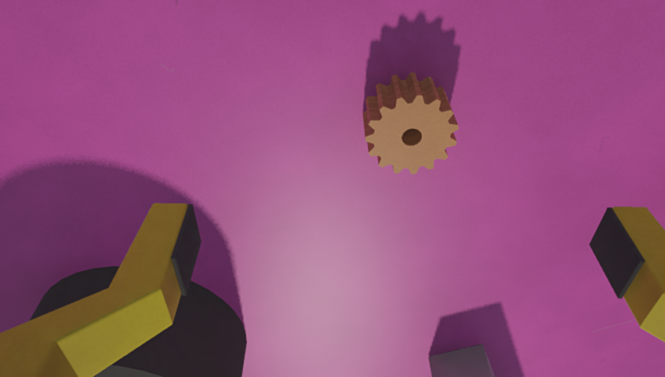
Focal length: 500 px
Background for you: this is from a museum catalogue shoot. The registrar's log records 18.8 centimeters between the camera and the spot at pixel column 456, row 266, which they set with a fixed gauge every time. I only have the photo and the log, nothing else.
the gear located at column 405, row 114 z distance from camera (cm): 13.2
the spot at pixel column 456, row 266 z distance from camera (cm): 18.8
